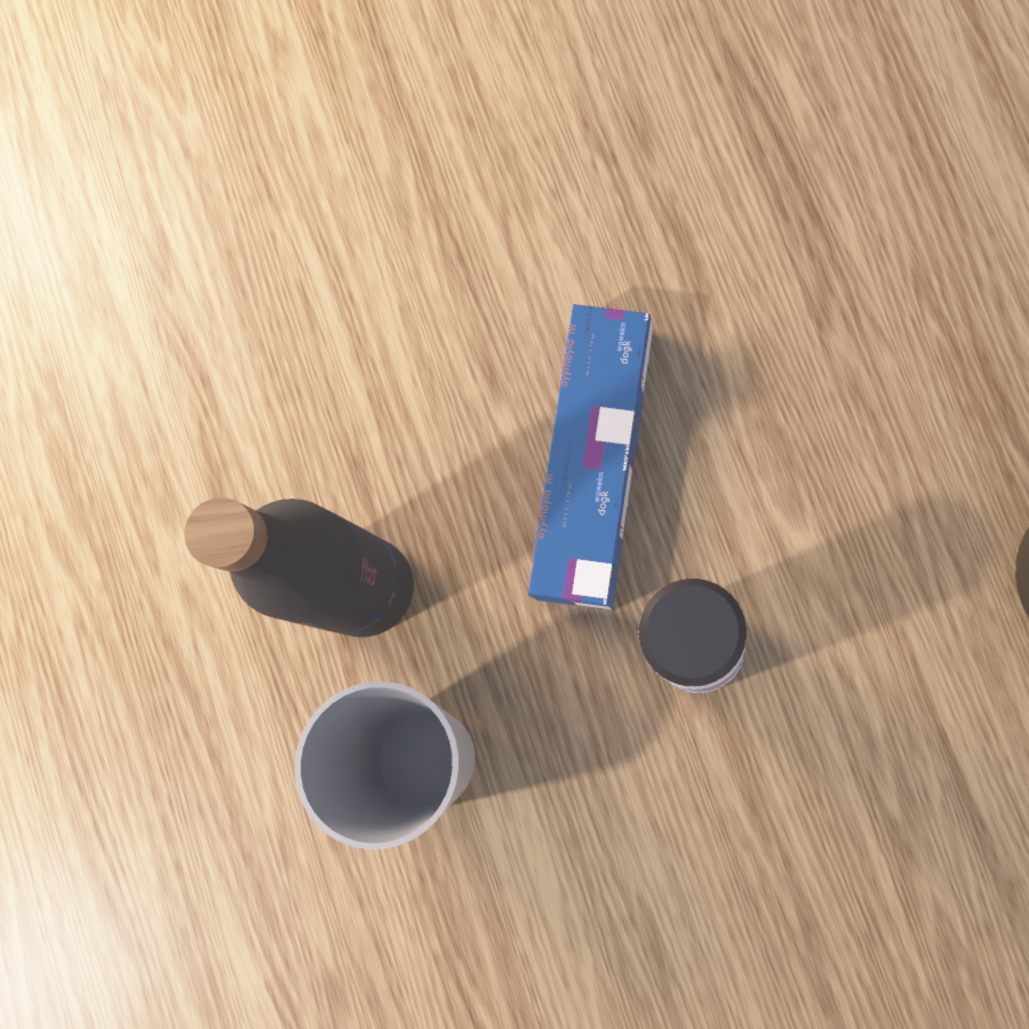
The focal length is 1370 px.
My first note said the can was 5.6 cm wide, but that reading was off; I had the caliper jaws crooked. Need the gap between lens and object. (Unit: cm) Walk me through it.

Physical size ≈ 5.2 cm
Edges: (639, 635), (746, 635)
Apparent size = 746 - 639 = 107 px
Depth = focal length × physical size / apparent size = 1370 × 5.2 / 107 = 66.6 cm
